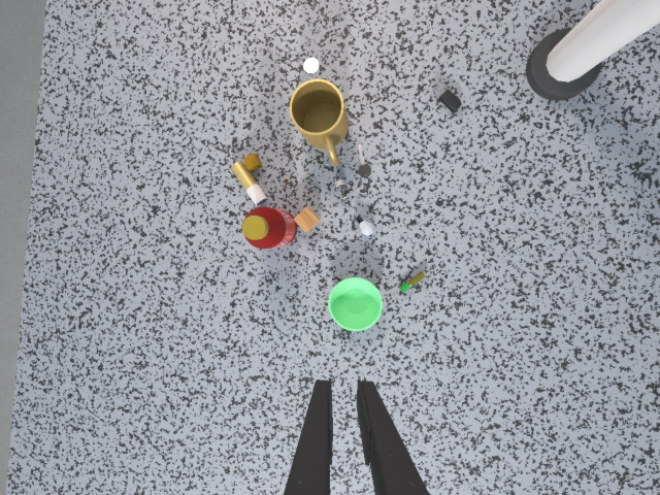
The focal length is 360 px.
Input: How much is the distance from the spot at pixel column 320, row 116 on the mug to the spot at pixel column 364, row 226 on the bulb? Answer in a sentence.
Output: That's roughly 181 millimeters.
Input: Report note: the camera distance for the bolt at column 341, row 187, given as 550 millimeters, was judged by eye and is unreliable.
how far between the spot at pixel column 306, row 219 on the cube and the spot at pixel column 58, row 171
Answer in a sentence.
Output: It comes to 440 millimeters.
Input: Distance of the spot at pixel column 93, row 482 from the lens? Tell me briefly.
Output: Depth: 631 millimeters.
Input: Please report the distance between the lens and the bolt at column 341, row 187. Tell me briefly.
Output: Around 542 millimeters.
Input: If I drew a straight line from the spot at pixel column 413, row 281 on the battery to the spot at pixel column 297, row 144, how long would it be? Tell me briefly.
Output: Just about 271 millimeters.
